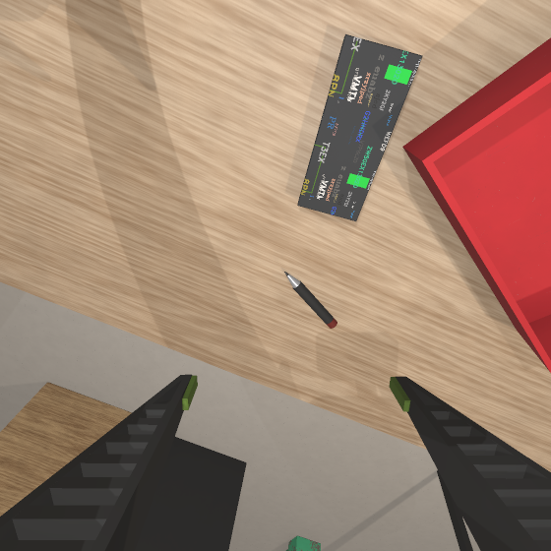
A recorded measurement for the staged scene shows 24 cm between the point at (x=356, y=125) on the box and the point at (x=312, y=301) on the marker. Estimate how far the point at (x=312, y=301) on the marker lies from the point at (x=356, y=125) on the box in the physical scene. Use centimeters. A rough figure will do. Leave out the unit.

24

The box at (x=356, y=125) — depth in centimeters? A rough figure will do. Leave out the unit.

32

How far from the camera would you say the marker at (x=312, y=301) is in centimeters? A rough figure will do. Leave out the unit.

46

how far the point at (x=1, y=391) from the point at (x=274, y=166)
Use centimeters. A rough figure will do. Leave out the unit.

282

